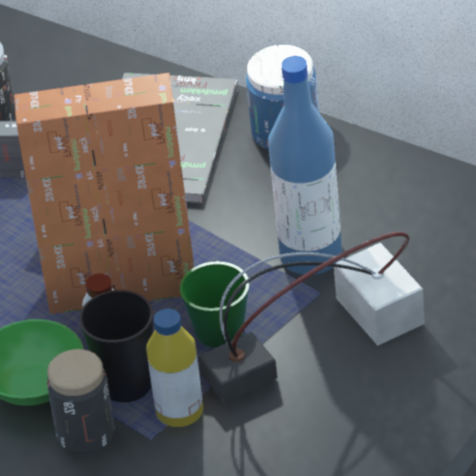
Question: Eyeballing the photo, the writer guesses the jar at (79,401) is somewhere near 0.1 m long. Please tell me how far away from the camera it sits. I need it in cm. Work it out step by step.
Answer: Physical span: about 12.1 cm
Edge pixels: (71, 351), (88, 451)
Span in the image = sqrt((88 - 71)^2 + (451 - 351)^2) = 101 px
Focal length: about 2990 px
Distance from the camera = focal length * physical span / span in the image = 2990 * 12.1 / 101 = 358.2 cm
